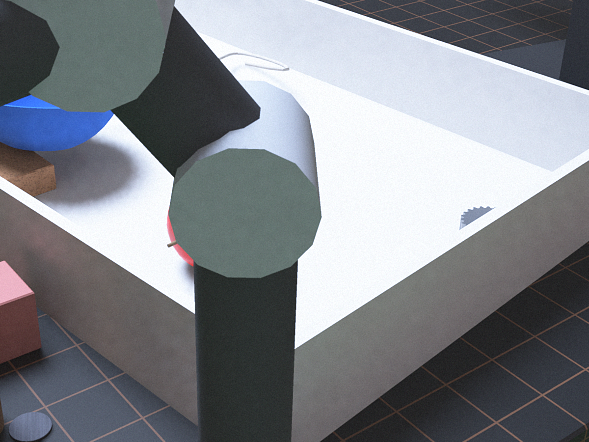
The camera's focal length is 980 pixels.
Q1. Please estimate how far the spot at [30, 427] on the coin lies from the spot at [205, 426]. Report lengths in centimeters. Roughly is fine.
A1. 15

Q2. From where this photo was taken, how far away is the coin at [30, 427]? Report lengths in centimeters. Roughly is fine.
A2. 52

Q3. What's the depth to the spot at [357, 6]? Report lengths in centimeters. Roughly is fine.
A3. 112

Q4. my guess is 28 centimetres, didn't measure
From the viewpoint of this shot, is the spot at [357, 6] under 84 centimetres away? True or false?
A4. False.

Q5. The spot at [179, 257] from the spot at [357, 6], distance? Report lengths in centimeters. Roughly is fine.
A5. 55

